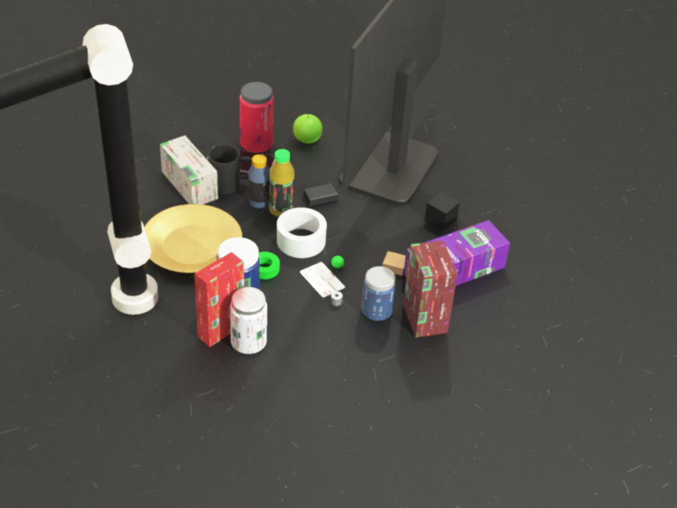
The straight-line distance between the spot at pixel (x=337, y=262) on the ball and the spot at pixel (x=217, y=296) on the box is 0.32 m.
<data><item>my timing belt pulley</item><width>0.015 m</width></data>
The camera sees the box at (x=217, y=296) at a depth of 2.09 m.
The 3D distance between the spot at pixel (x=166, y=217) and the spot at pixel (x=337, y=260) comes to 0.38 m.
